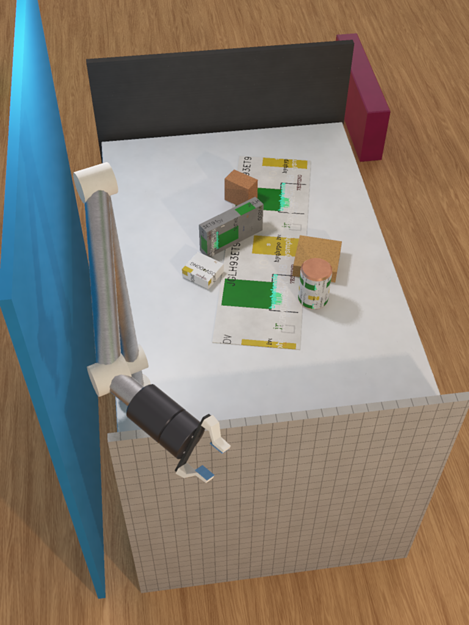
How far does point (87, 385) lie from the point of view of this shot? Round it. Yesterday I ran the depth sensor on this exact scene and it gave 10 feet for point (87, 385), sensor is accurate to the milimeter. 10 feet
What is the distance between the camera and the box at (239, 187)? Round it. roughly 9 feet
